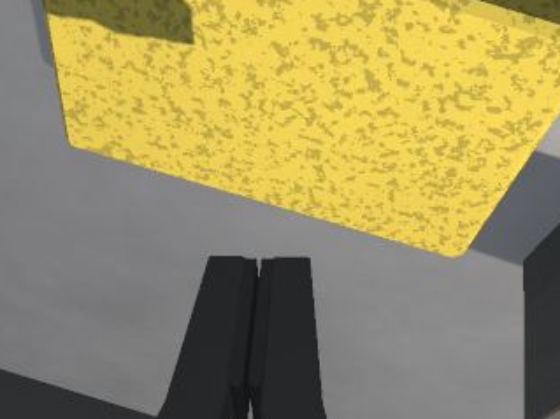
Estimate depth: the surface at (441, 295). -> Roughly 8.8 inches.
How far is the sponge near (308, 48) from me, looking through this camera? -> Maybe 4.9 inches.
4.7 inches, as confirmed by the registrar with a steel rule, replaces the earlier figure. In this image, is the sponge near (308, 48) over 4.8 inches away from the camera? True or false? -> False
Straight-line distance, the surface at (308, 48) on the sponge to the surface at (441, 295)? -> It comes to 4.9 inches.
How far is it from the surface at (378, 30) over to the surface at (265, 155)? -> 1.7 inches
